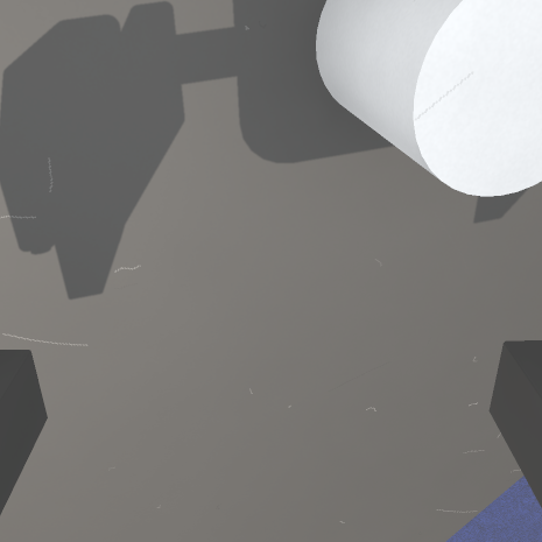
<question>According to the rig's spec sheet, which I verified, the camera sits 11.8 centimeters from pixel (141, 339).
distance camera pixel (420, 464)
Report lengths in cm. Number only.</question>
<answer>16.4</answer>
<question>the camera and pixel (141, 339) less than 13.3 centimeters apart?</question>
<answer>Yes.</answer>
